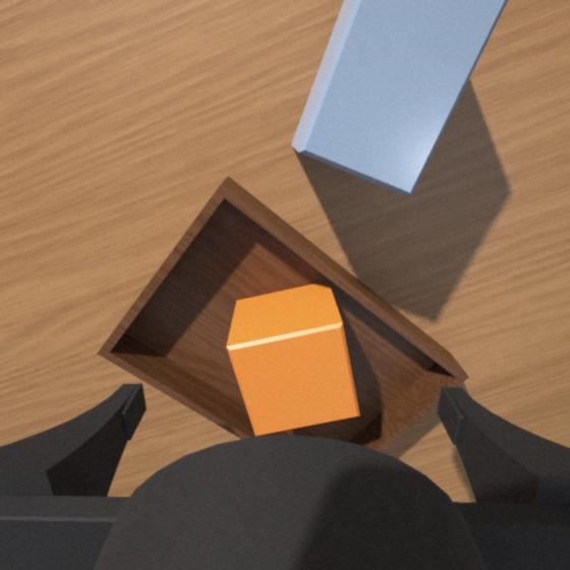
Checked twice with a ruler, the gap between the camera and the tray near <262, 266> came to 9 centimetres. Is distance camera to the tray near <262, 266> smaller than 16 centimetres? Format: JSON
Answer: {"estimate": true}
